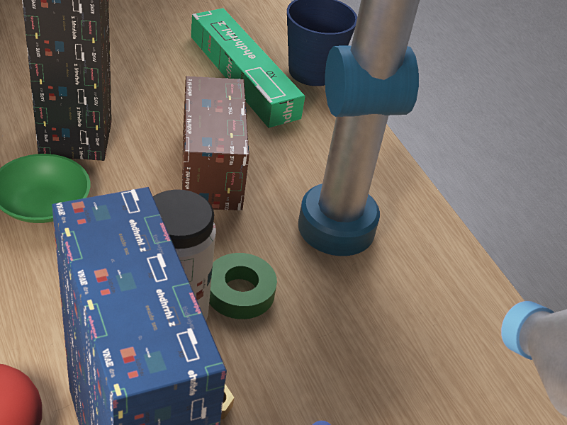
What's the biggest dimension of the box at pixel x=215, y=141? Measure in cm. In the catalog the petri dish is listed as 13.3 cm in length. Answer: 14.6 cm.
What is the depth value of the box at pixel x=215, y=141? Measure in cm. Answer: 84.2 cm.
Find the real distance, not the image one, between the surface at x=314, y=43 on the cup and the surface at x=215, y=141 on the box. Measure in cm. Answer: 23.6 cm.
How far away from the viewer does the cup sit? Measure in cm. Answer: 100.9 cm.
